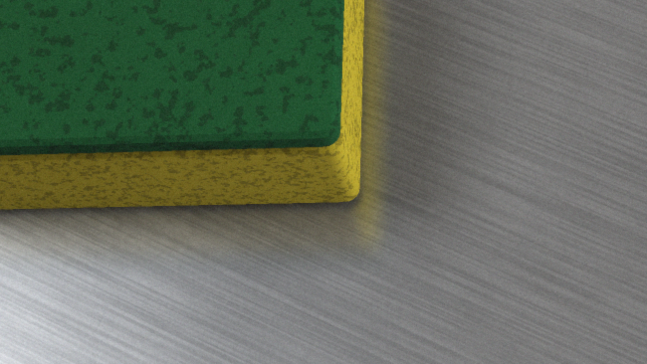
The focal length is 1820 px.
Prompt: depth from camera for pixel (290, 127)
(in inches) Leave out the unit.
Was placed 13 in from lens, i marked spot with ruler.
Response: 13

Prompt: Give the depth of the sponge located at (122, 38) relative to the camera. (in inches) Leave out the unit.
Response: 13.5

